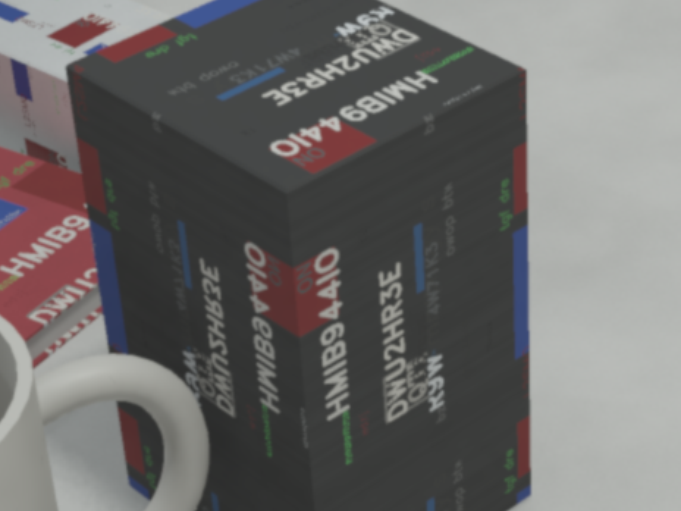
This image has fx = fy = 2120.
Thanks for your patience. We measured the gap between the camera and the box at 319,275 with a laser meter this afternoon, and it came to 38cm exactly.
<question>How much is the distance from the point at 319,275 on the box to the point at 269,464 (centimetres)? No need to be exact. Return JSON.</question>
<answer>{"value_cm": 5}</answer>
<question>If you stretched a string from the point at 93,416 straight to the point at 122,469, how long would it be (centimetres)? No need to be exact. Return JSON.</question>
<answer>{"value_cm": 2}</answer>
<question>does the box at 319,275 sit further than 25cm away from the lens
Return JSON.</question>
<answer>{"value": true}</answer>
